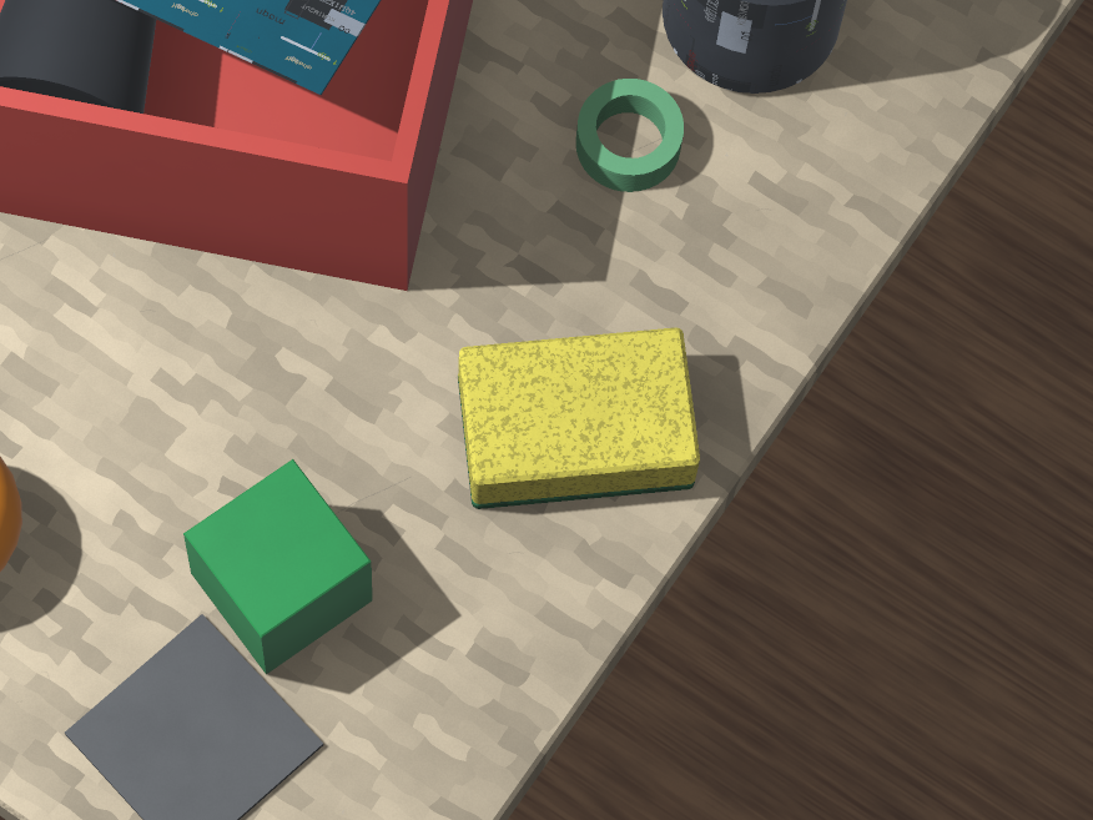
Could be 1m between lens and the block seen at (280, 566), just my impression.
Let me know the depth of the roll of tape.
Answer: 1.6m
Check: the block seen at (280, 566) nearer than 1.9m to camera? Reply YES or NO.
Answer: YES
